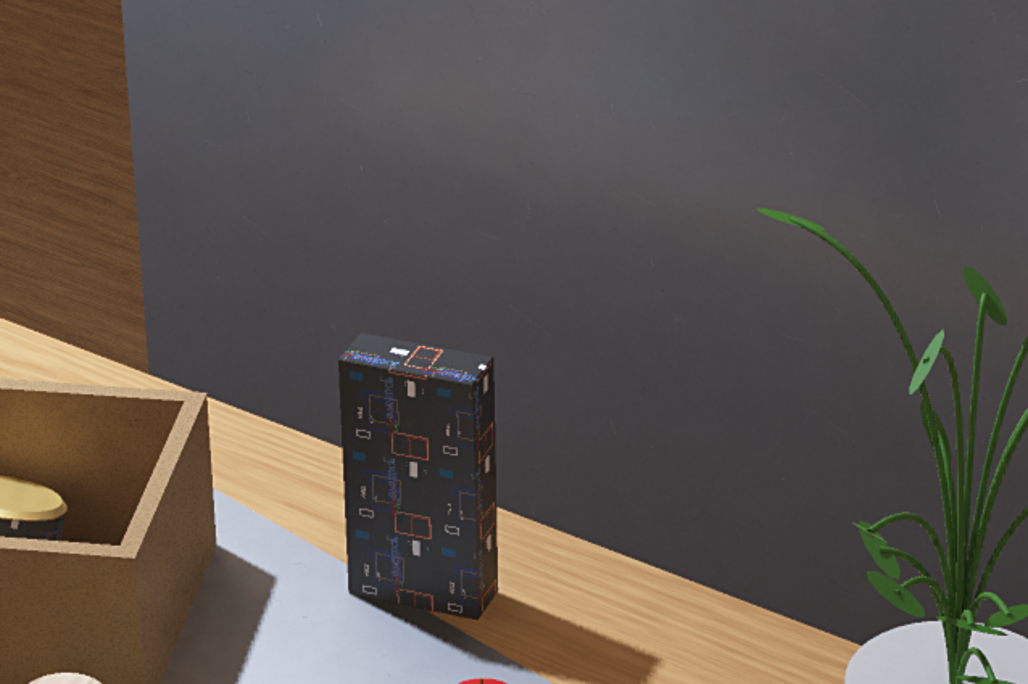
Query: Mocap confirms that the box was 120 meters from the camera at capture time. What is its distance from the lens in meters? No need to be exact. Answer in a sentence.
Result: That 120 meters doesn't fit this picture. I'd estimate 2.4 meters.
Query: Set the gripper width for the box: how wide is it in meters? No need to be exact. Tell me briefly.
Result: Around 0.1 meters, I'd say.
